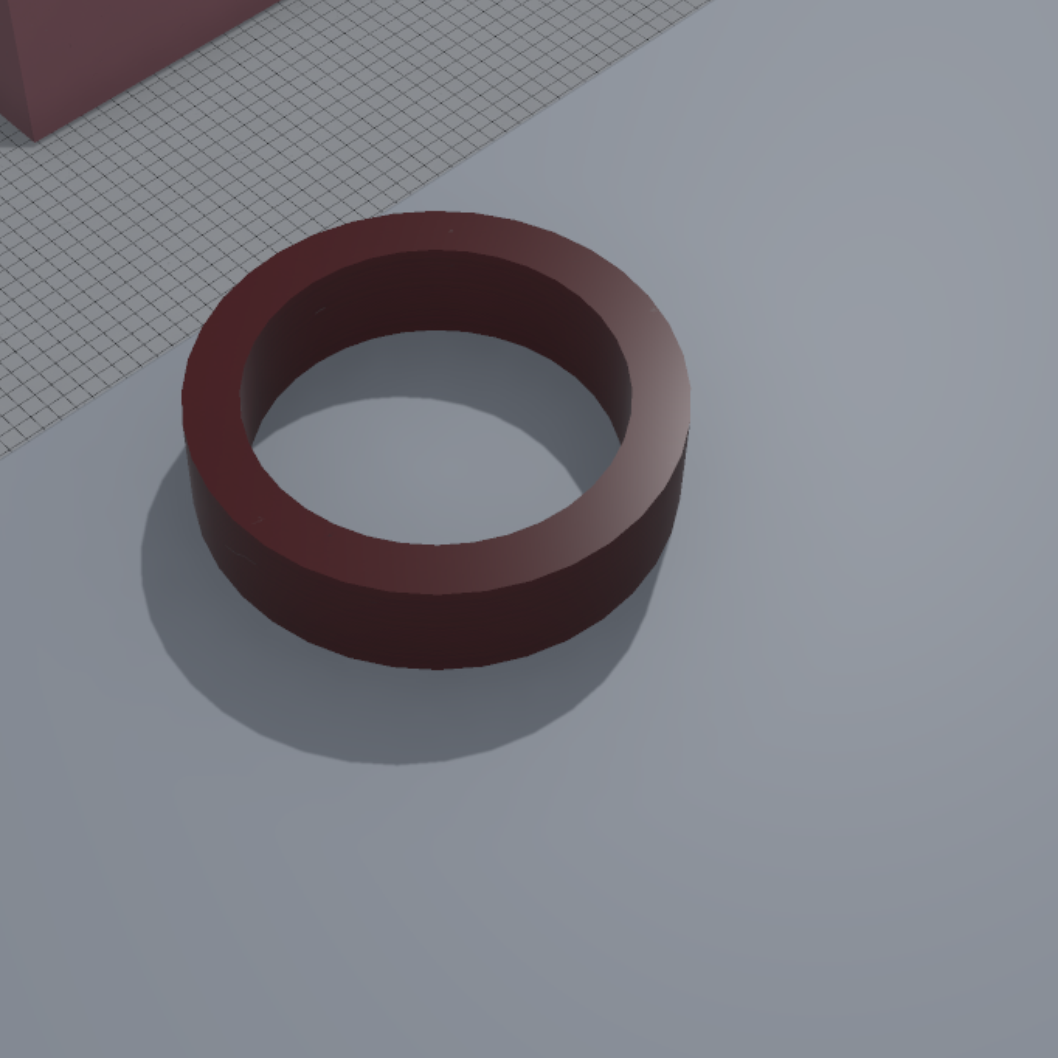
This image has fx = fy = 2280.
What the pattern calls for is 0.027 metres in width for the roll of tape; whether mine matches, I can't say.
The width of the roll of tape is 0.095 metres.
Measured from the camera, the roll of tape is 0.412 metres away.
